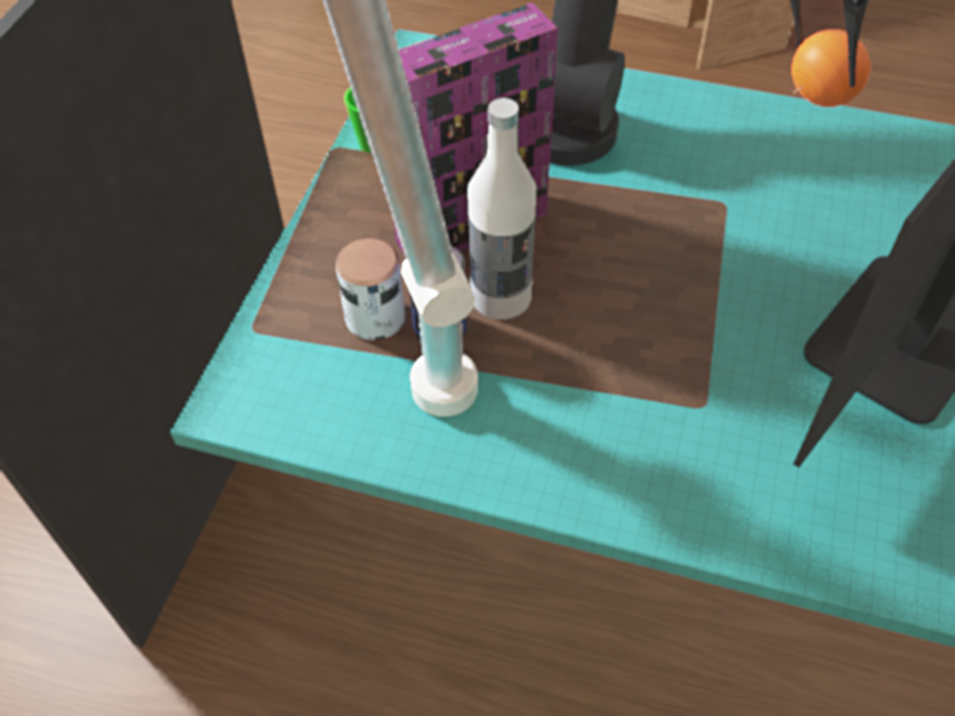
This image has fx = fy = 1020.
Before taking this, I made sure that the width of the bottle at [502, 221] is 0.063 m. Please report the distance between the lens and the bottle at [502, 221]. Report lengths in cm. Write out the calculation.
Physical size = 6.3 cm (given)
Edges: (469, 208), (534, 208)
Size in the image = 534 - 469 = 65 px
Depth = focal length * physical size / size in the image = 1020 * 6.3 / 65 = 98.9 cm
